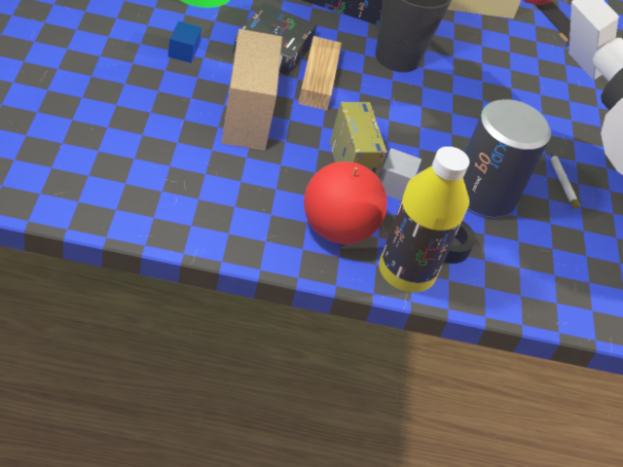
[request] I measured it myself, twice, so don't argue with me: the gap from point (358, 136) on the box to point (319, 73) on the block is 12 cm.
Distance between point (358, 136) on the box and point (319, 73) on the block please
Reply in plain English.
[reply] Straight-line distance, point (358, 136) on the box to point (319, 73) on the block: 12 cm.
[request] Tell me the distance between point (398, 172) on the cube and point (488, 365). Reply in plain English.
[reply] Going straight from point (398, 172) on the cube to point (488, 365) covers 69.1 cm.
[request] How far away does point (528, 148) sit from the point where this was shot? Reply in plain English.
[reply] The range from the camera to point (528, 148) is 76.6 cm.
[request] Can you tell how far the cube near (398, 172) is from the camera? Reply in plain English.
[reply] The camera sees the cube near (398, 172) at a depth of 80.3 cm.
